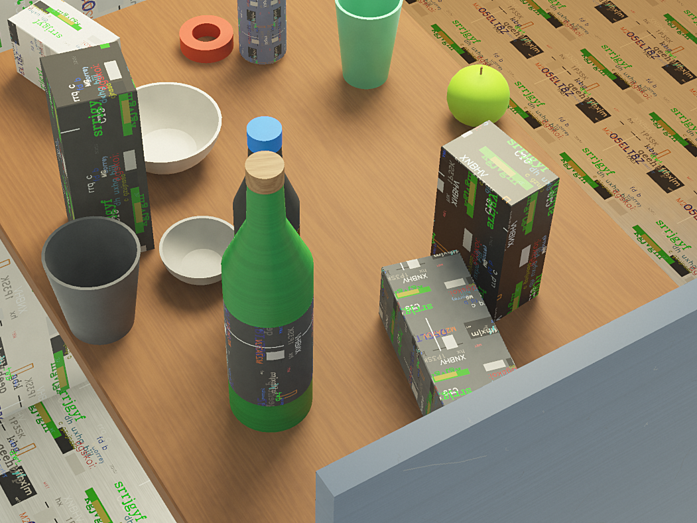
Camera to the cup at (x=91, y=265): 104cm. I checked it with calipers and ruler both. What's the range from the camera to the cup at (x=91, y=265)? 104cm
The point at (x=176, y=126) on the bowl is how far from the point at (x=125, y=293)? roughly 22cm
